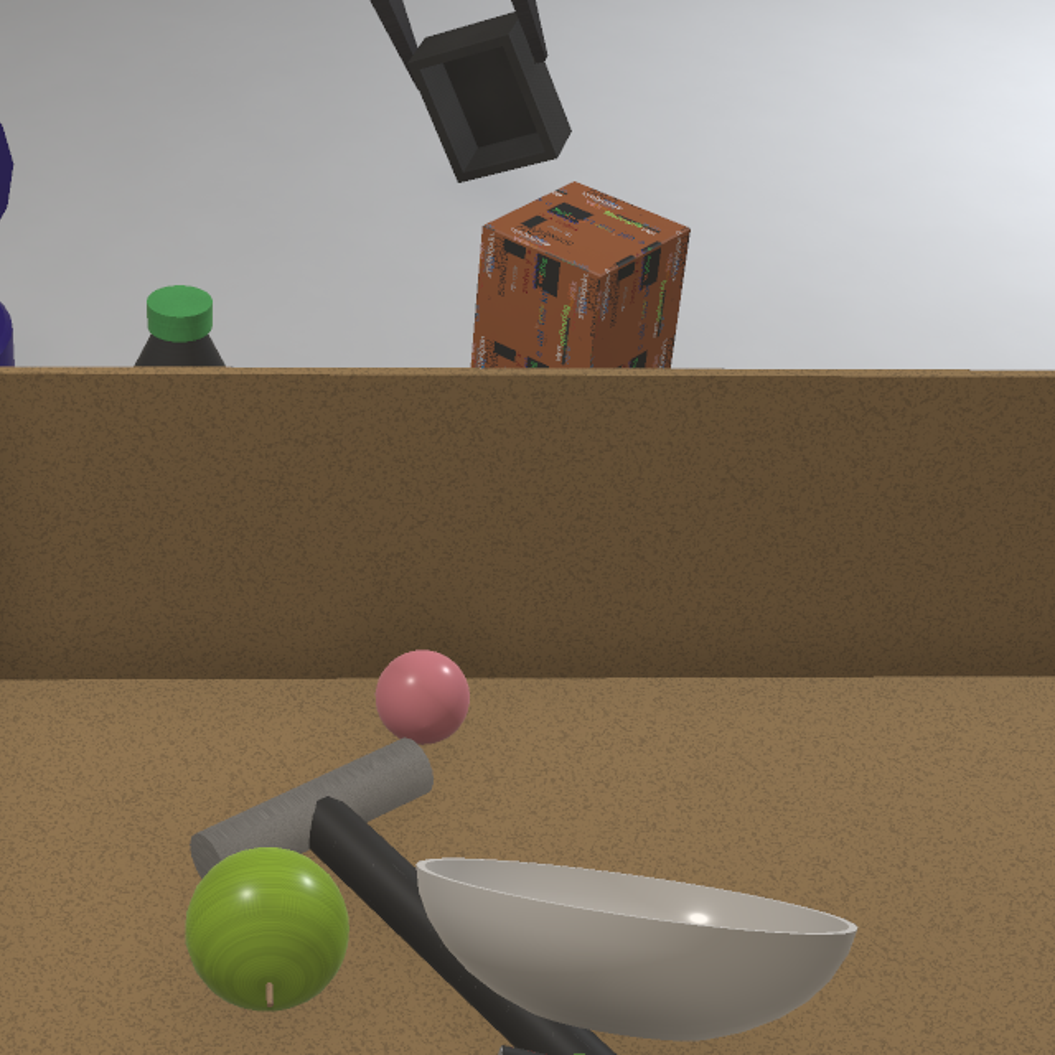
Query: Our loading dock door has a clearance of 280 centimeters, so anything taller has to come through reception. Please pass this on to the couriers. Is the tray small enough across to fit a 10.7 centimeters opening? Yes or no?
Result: yes
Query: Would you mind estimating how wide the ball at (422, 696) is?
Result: 4.1 centimeters
